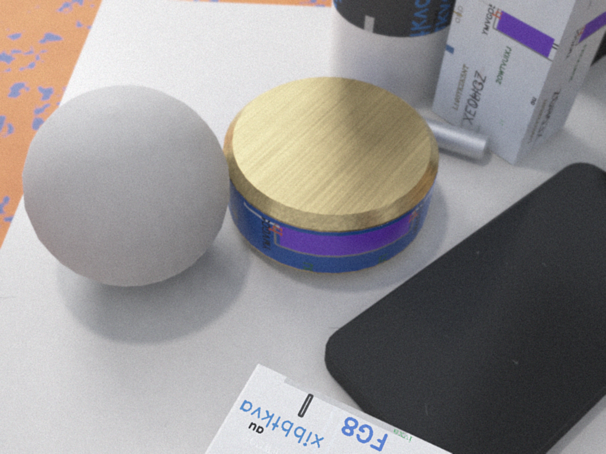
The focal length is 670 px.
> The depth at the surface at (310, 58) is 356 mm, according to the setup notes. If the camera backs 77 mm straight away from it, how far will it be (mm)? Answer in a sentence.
That would be 433 mm.
